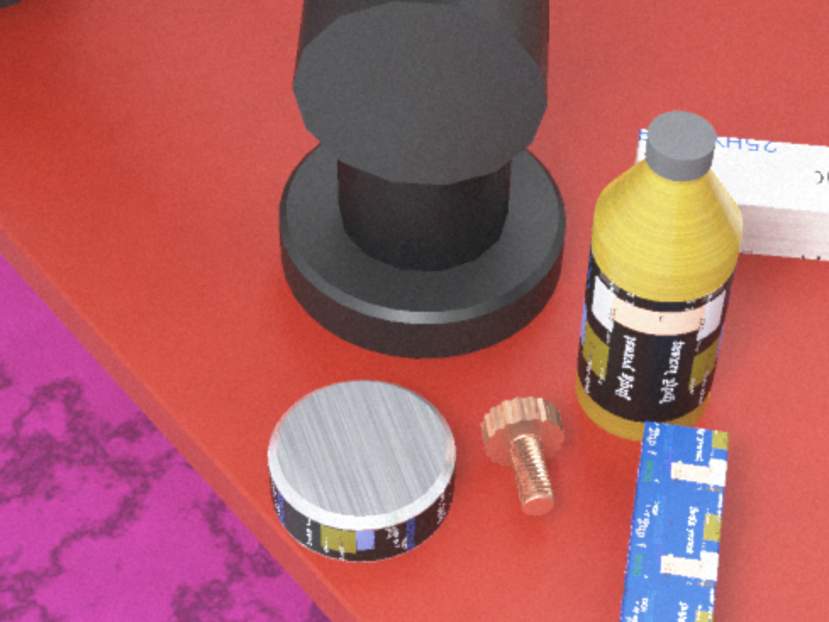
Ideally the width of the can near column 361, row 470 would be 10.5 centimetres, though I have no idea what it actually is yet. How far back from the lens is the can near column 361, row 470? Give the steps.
True size ≈ 8.2 cm
Edge pixels: (270, 471), (453, 471)
Size in pixels = 453 − 270 = 183 px
Focal length ≈ 2050 px
Distance = focal length × true size / size in pixels = 2050 × 8.2 / 183 = 91.9 cm
